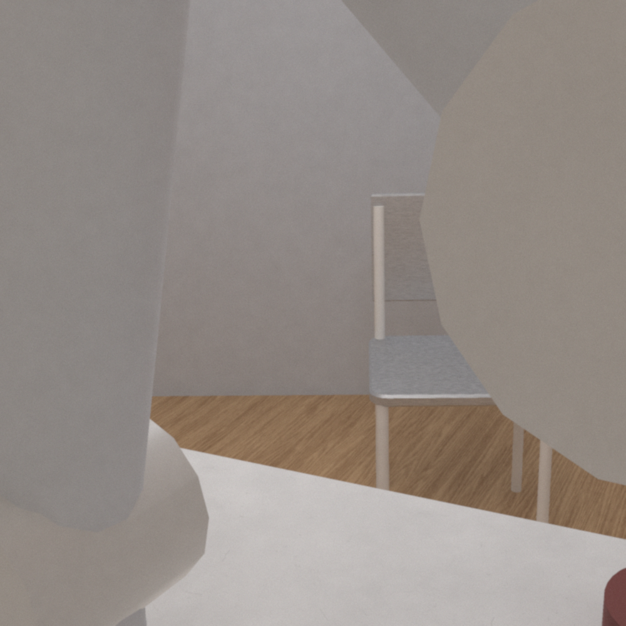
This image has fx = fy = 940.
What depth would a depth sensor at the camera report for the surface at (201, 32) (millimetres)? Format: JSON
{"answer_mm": 2982}
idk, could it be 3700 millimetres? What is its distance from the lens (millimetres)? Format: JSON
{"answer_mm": 2982}
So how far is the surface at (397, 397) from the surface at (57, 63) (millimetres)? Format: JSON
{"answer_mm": 1853}
